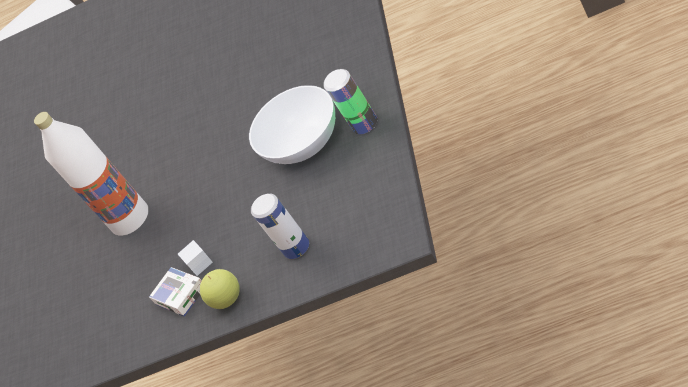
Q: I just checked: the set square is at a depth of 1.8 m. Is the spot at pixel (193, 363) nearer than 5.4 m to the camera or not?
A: Yes.
